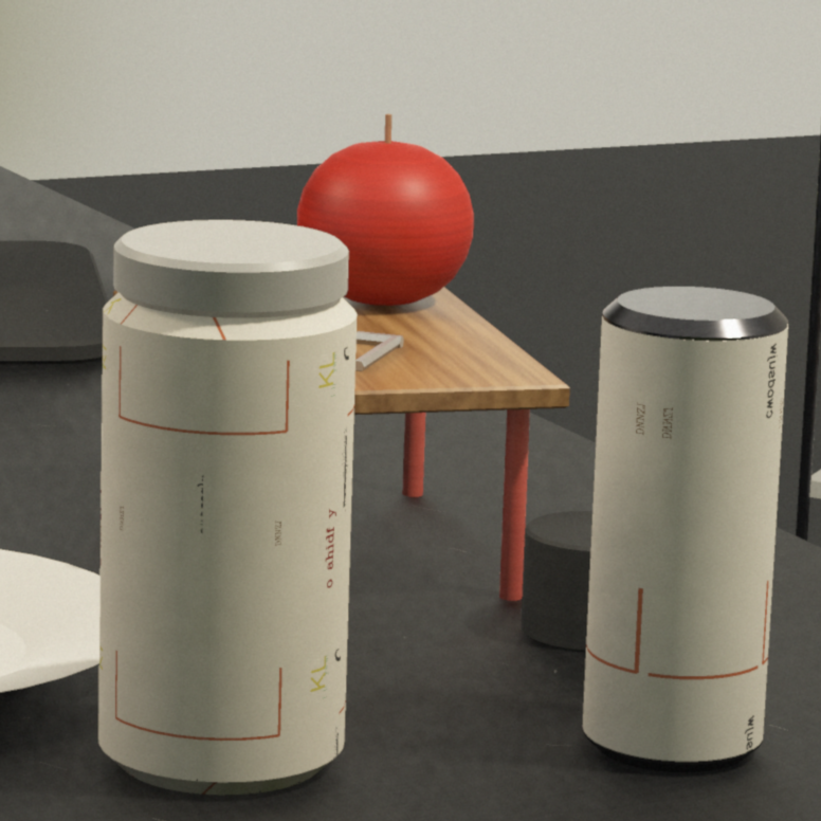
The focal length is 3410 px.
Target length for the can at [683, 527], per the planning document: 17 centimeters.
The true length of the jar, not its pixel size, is 16 centimeters.
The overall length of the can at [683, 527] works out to 14 centimeters.
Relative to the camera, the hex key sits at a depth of 114 centimeters.
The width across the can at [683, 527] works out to 5 centimeters.
